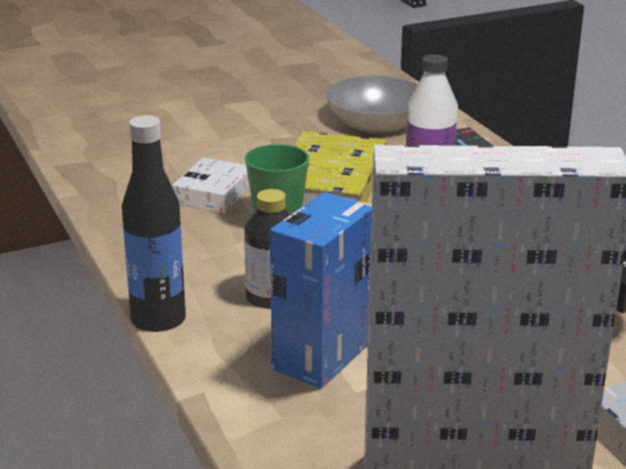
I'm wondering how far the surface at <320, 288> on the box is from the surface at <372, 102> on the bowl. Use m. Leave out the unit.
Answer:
0.725
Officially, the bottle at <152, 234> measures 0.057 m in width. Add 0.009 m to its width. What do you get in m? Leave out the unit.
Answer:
0.066
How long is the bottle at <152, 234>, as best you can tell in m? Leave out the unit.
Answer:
0.233
